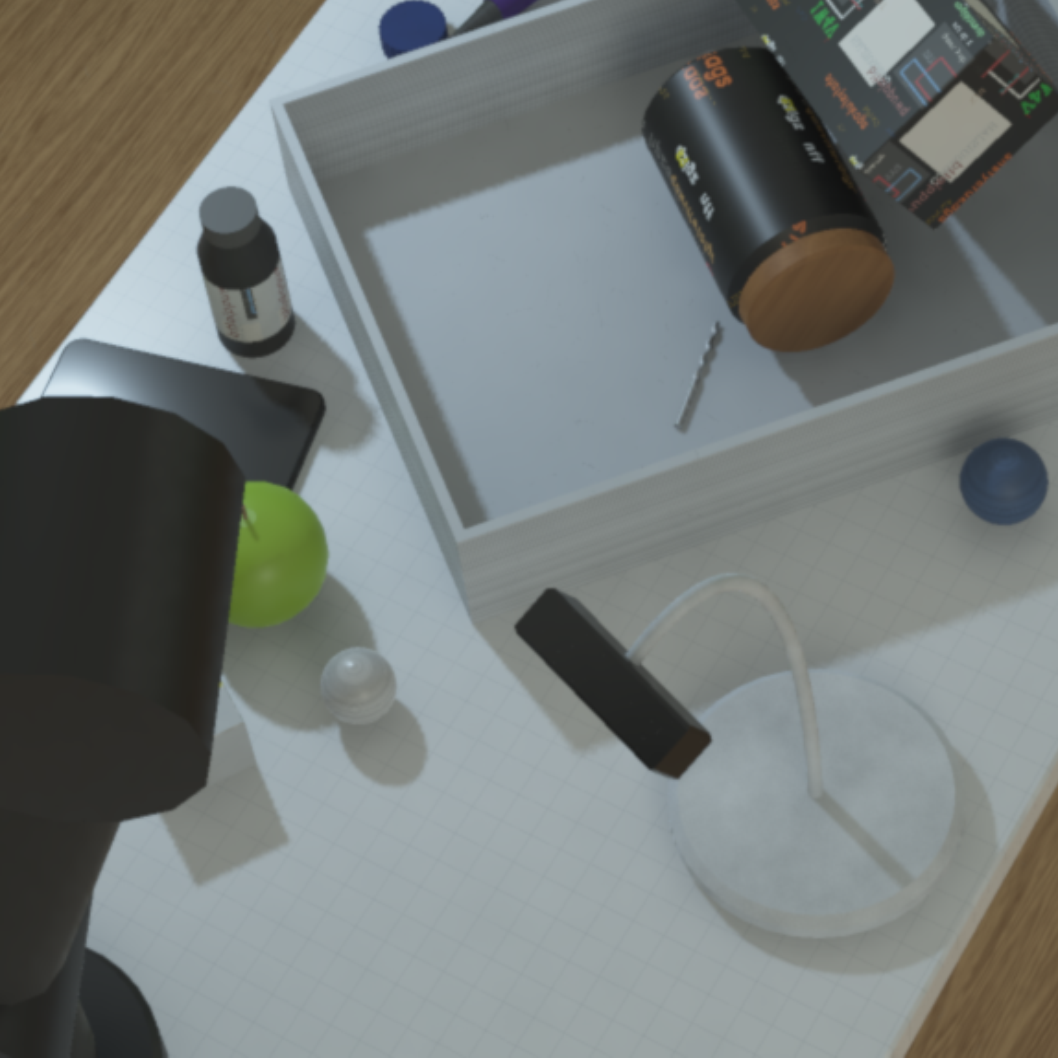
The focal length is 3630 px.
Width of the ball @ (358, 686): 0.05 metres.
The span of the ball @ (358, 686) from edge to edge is 0.05 metres.
